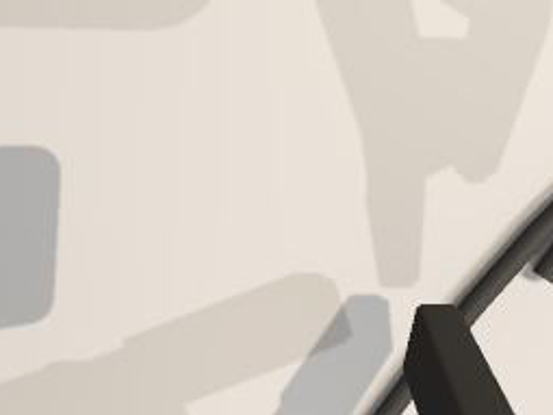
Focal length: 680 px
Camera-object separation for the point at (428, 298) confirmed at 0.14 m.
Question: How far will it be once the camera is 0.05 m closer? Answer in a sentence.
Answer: That would be 0.09 m.

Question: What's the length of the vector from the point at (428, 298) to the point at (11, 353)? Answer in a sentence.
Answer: It comes to 0.086 m.

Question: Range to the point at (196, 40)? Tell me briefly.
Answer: Depth: 0.122 m.

